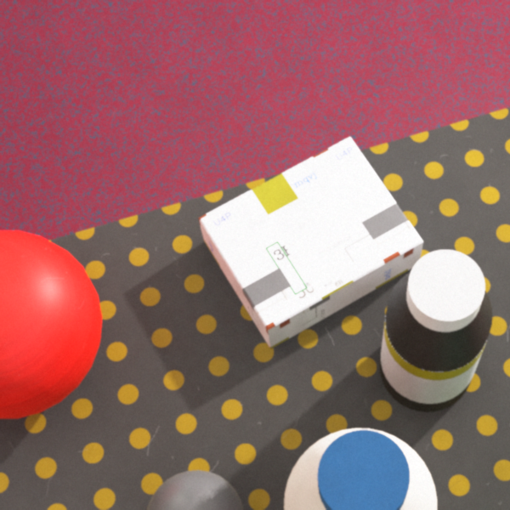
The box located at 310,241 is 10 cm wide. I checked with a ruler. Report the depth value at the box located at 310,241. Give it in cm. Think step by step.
True span ≈ 10.0 cm (your figure)
Opposite edges: (231, 285), (389, 194)
Apparent span = √((389 - 231)² + (285 - 194)²) = 182 px
Focal length ≈ 1150 px
Distance from the camera = focal length × true span / apparent span = 1150 × 10.0 / 182 = 63.2 cm
